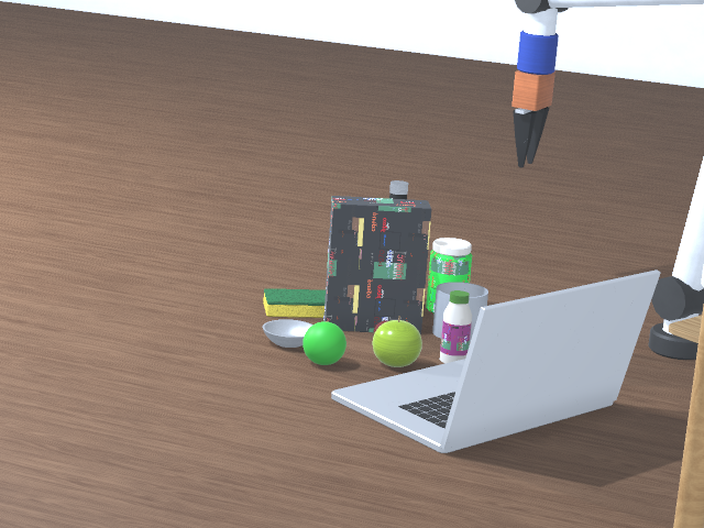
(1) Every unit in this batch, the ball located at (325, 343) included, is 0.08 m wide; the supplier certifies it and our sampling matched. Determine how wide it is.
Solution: 0.08 m.
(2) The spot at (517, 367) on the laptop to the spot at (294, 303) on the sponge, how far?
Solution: 0.73 m.
